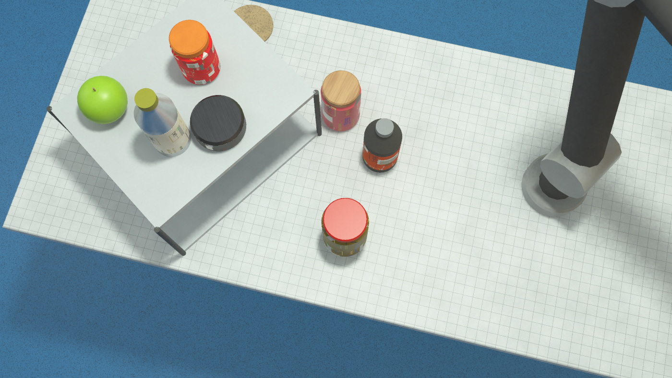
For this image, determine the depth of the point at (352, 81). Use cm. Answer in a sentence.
The point at (352, 81) has a depth from the camera of 122.2 centimeters.
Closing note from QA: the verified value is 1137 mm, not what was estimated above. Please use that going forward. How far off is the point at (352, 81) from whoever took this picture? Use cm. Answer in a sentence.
The camera sees the point at (352, 81) at a depth of 113.7 centimeters.
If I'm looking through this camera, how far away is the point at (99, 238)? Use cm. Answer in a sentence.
The point at (99, 238) has a depth from the camera of 118.7 centimeters.
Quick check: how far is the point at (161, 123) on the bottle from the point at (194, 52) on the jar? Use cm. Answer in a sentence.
The Euclidean distance from the point at (161, 123) on the bottle to the point at (194, 52) on the jar measures 11.7 centimeters.
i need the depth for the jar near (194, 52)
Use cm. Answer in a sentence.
The camera sees the jar near (194, 52) at a depth of 97.6 centimeters.
